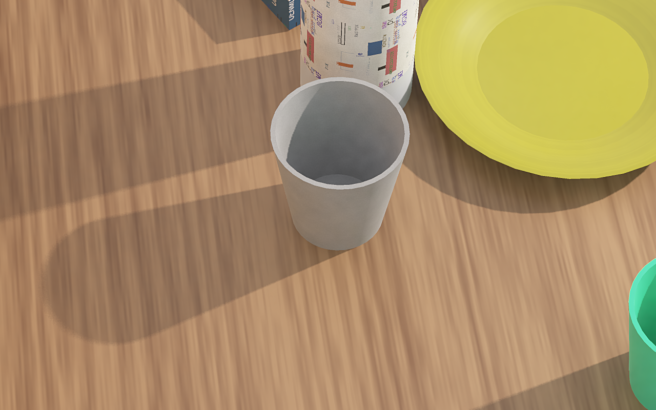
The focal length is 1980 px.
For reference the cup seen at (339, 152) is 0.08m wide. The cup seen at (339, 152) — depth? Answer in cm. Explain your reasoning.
Physical span = 8.0 cm, as given
Opposite edges: (271, 139), (395, 182)
Apparent span = √((395 − 271)² + (182 − 139)²) = 131 px
Distance from the camera = focal length × physical span / apparent span = 1980 × 8.0 / 131 = 120.9 cm
